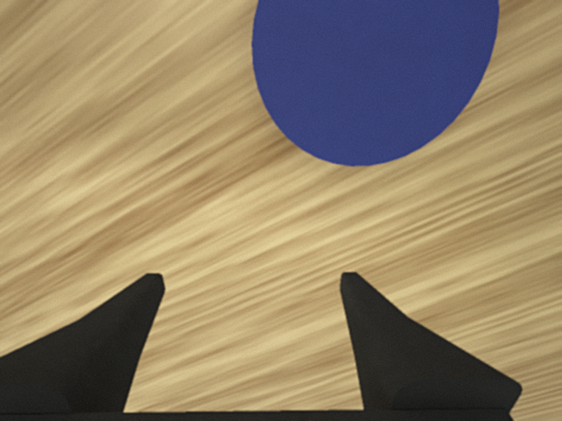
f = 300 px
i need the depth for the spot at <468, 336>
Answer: That's 8.6 inches.
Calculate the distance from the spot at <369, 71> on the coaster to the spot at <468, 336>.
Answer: I'd say 7.8 inches.
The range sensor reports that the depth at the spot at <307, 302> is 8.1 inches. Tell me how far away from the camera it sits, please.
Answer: The stated value is 8.1 inches.
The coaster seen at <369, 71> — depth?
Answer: 5.3 inches.
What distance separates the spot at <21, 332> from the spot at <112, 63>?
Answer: Straight line: 8.5 inches.
